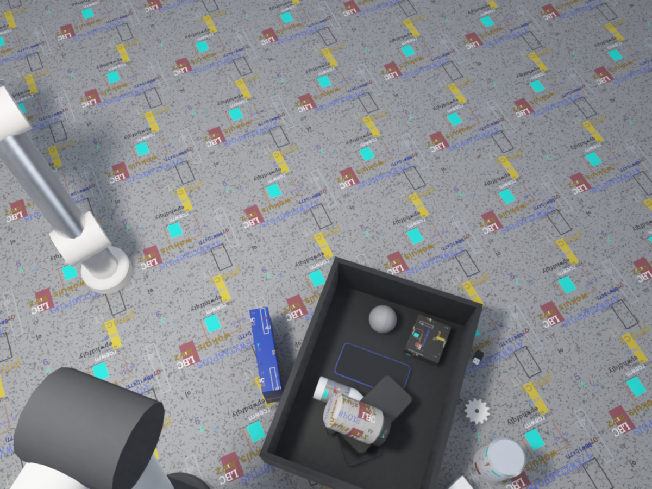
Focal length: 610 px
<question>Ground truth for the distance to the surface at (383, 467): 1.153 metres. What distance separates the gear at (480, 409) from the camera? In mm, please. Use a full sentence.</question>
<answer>The gear at (480, 409) has a depth from the camera of 1189 mm.</answer>
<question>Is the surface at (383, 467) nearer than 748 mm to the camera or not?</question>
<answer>no</answer>
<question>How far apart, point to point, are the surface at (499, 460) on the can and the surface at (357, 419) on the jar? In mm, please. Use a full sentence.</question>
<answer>Measured point to point, the surface at (499, 460) on the can and the surface at (357, 419) on the jar are 253 mm apart.</answer>
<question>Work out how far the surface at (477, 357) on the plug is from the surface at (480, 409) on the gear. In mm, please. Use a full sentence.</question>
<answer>Measured in 3D, the distance from the surface at (477, 357) on the plug to the surface at (480, 409) on the gear is 106 mm.</answer>
